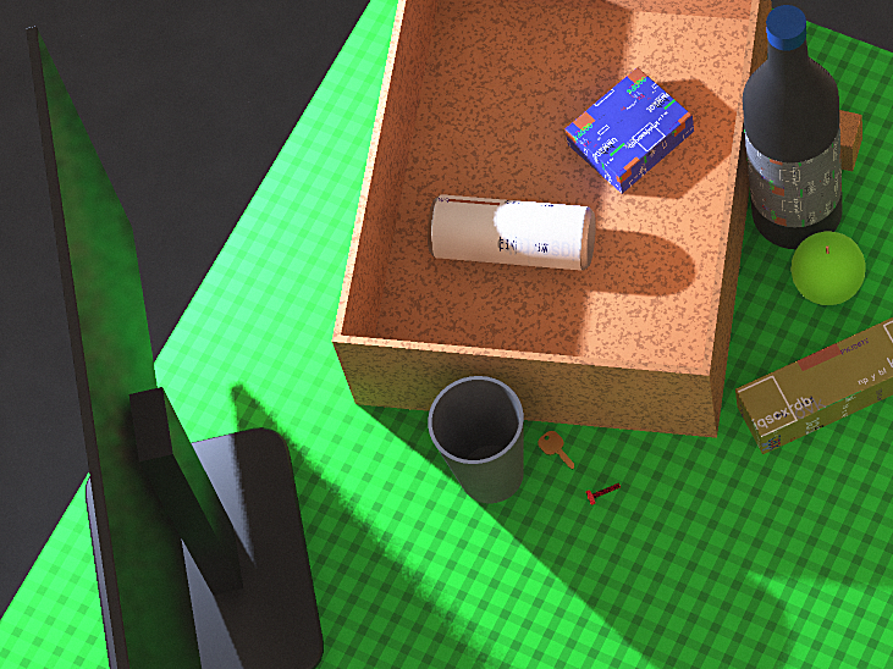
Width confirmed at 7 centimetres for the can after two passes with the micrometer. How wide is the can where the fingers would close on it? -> 7 centimetres
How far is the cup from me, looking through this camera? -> 334 centimetres
